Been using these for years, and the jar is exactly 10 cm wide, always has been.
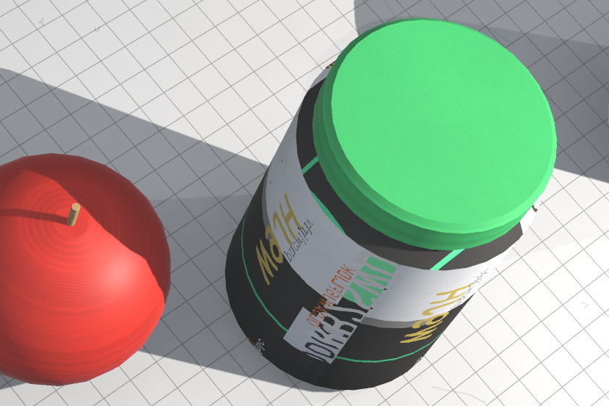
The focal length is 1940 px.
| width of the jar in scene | 10 cm |
